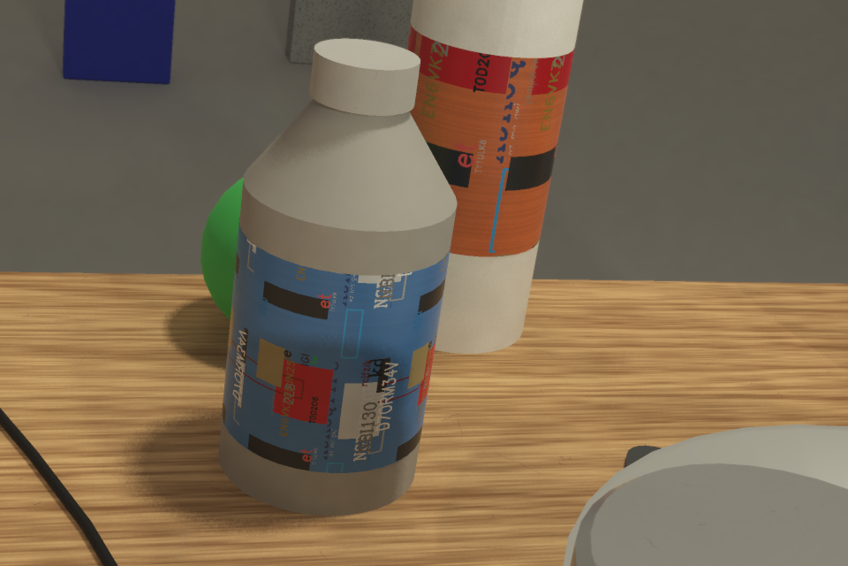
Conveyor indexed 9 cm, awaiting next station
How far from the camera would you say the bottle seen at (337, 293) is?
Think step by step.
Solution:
Physical span ≈ 14.0 cm
Edges: (302, 512), (372, 40)
Span in the image = √((372 - 302)² + (512 - 40)²) = 477 px
Focal length ≈ 1420 px
Depth = focal length × physical span / span in the image = 1420 × 14.0 / 477 = 41.7 cm
